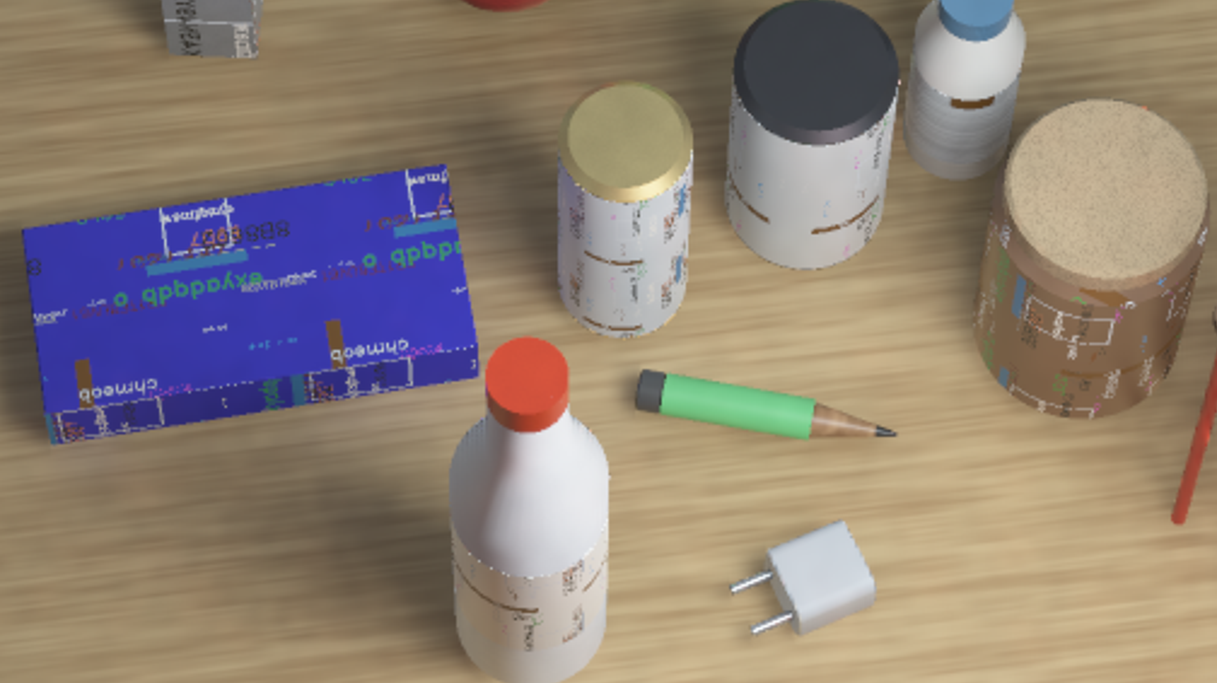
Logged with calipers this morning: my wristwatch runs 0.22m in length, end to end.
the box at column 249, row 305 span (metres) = 0.18
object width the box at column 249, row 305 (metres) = 0.09
